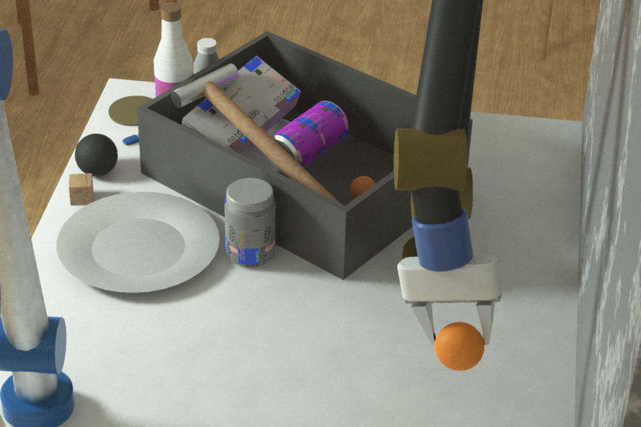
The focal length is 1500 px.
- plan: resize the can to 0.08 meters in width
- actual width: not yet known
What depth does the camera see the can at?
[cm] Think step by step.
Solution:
True size: about 6.4 cm
Endpoints: (300, 115), (326, 150)
Size in pixels = sqrt((326 - 300)^2 + (150 - 115)^2) = 44 px
Depth = focal length * true size / size in pixels = 1500 * 6.4 / 44 = 218.2 cm
